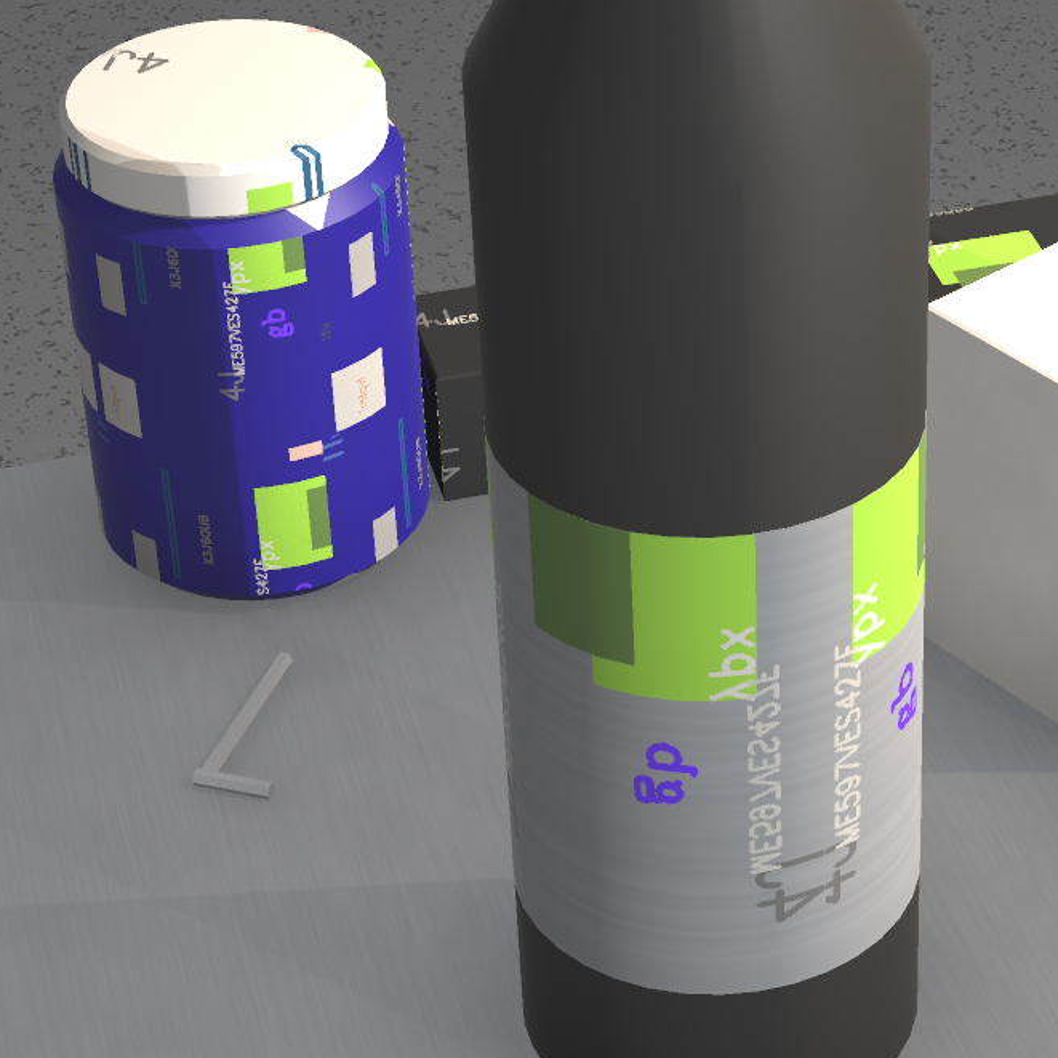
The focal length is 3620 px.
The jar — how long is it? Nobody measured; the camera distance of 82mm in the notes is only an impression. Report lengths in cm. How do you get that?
Distance from the camera: about 92.2 cm
Edges: (209, 21), (285, 595)
Size in pixels = sqrt((285 - 209)^2 + (595 - 21)^2) = 579 px
Real size = distance from the camera * size in pixels / focal length = 92.2 * 579 / 3620 = 14.7 cm
